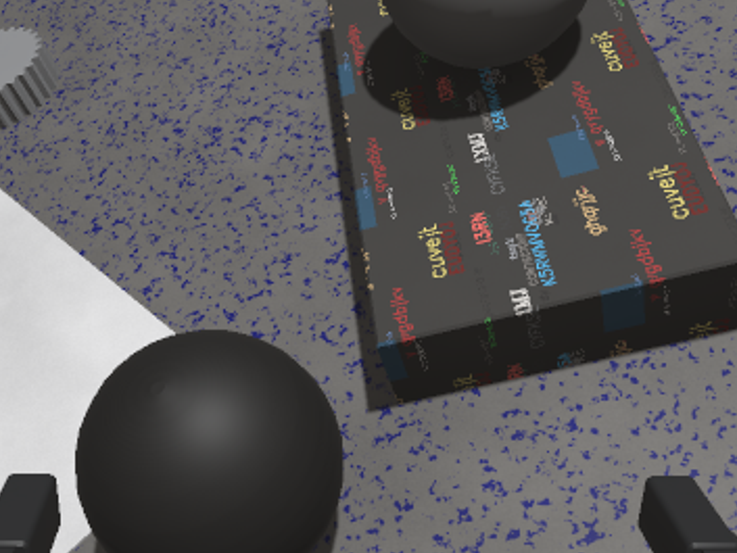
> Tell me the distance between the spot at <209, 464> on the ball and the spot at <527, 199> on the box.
12.3 cm.
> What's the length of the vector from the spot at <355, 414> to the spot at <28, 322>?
13.3 cm.
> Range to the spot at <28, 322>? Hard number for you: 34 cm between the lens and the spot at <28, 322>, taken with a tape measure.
34 cm.
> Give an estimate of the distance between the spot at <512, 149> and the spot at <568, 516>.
11 cm.
